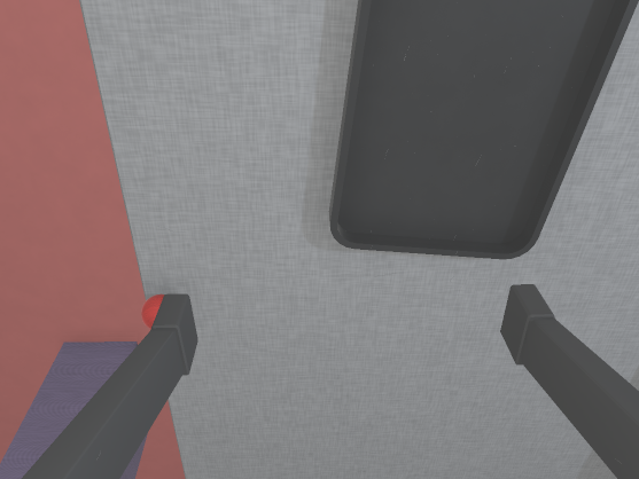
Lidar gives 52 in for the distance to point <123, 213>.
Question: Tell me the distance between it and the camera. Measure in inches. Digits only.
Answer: 52

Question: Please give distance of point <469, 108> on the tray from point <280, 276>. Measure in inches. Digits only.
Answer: 9.9

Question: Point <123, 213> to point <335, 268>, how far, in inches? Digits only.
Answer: 37.3

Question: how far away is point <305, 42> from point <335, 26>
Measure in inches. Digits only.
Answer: 1.1

